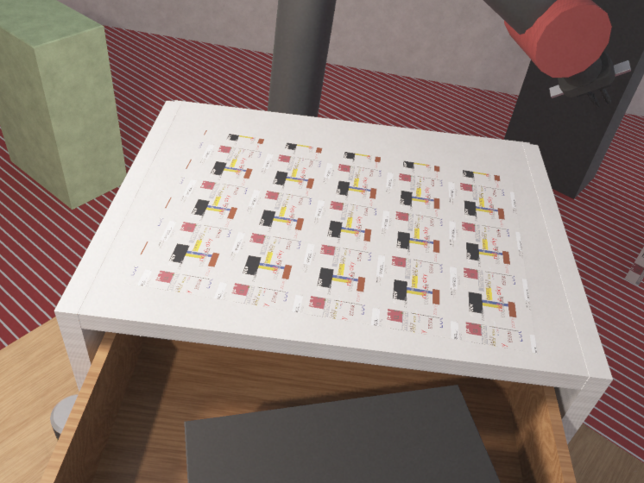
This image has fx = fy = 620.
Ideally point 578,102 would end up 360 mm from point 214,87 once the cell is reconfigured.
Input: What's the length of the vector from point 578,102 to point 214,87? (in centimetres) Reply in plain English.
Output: 183.6 cm
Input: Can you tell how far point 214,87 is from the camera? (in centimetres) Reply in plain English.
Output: Estimated at 335 cm.
